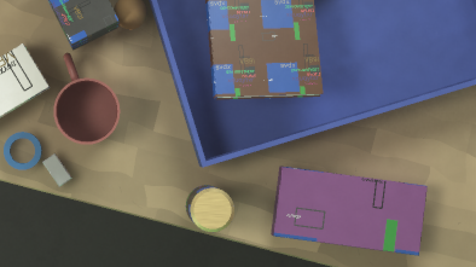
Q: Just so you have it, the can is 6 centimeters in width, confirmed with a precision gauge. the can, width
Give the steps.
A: Real size = 6.0 cm (as stated)
No estimate is needed, so the answer is 6.0 cm.
